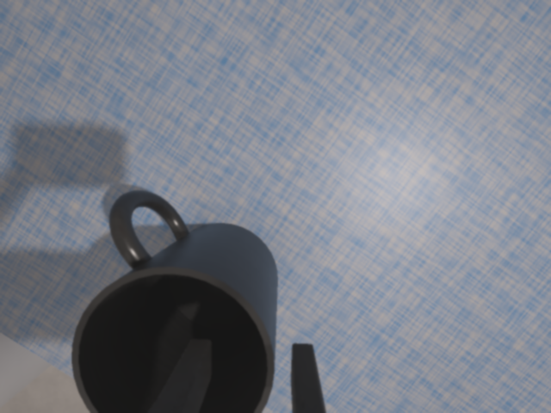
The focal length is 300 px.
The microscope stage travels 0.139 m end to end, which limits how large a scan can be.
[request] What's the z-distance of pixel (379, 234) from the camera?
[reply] 0.221 m.
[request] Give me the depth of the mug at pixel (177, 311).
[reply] 0.224 m.
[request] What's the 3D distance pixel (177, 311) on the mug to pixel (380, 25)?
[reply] 0.252 m.
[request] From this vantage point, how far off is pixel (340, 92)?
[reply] 0.21 m.
